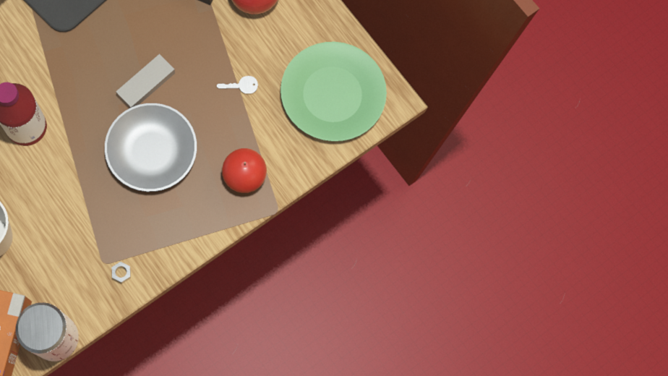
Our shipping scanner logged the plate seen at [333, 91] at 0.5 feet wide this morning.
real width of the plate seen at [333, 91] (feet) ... 0.5
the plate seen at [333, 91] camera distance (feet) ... 4.8
